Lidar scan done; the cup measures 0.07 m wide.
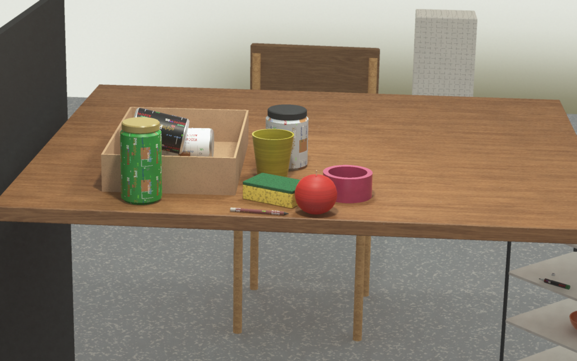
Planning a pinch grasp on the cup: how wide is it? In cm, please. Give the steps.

True span = 7.0 cm (as stated)
No estimate is needed, so the answer is 7.0 cm.
